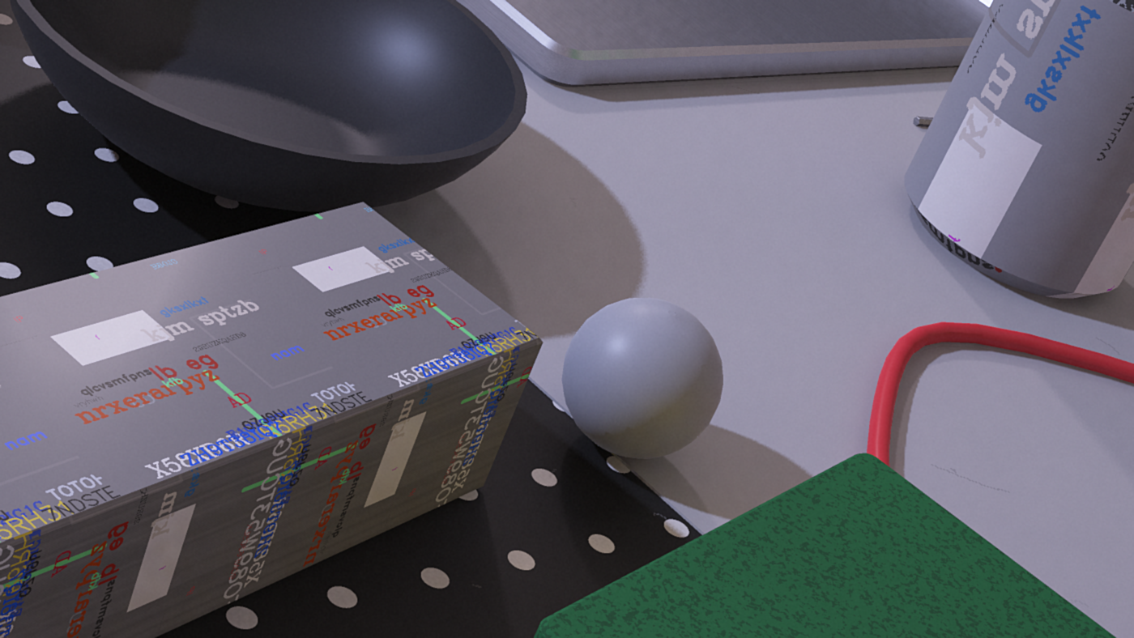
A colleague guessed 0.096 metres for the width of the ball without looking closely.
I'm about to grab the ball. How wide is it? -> 0.033 metres
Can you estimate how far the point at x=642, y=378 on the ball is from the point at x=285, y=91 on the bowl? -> 0.145 metres
